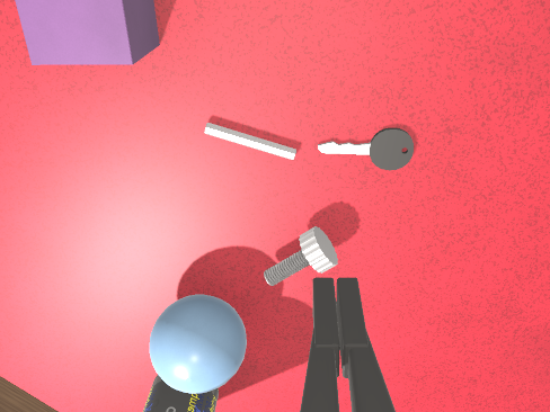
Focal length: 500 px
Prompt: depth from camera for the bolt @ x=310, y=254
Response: Depth: 31.3 centimeters.

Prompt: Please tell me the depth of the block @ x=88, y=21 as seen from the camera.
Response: Approximately 23.4 centimeters.

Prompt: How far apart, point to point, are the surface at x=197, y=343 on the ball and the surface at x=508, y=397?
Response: Straight line: 26.3 centimeters.

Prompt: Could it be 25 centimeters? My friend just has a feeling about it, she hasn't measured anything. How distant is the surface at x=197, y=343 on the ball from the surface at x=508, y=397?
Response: About 26.3 centimeters, straight-line.

